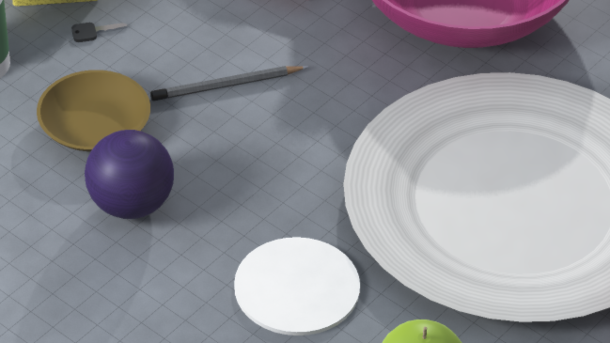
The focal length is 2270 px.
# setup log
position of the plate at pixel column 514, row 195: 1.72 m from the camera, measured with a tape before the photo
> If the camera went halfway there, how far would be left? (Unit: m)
That comes to 0.86 m.
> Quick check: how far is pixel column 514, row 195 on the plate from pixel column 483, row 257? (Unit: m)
0.07 m
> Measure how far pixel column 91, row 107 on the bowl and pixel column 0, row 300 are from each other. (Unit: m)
It comes to 0.2 m.
